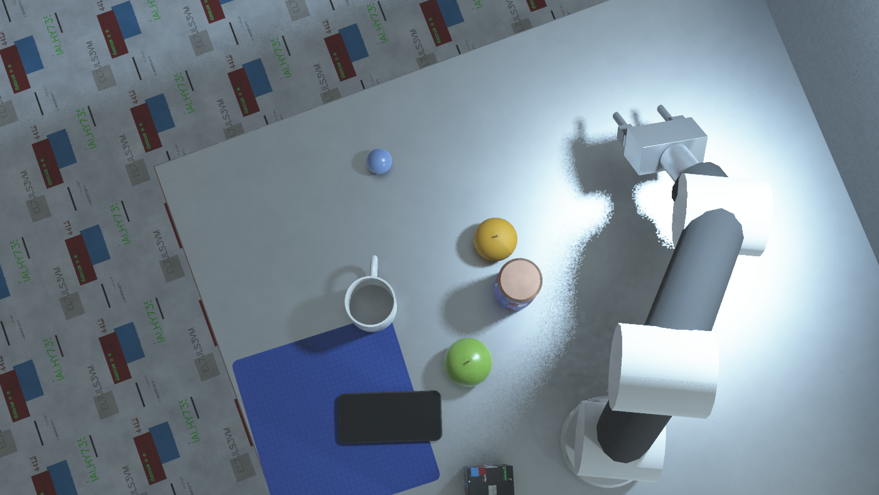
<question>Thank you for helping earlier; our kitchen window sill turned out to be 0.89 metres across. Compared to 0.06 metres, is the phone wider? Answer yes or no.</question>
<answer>yes</answer>
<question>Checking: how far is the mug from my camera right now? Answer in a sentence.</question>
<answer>I'd say 2.06 metres.</answer>
